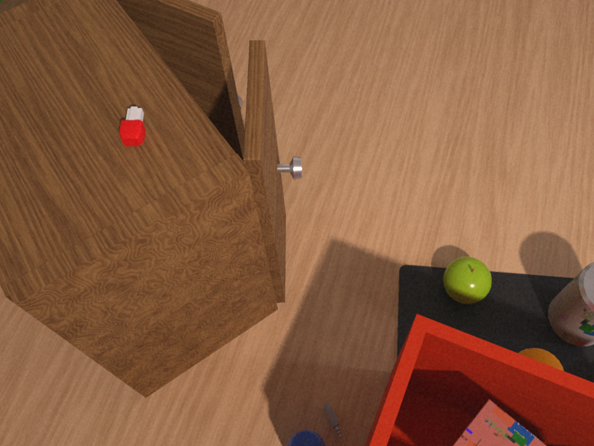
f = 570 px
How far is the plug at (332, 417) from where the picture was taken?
26.9 inches.
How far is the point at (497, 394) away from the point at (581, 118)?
20.5 inches.
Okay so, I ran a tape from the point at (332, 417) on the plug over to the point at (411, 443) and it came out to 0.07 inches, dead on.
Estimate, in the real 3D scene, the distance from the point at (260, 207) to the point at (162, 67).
5.9 inches.
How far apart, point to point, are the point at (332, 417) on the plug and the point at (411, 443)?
It looks closer to 3.8 inches, so I'd double-check that 0.07 inches.
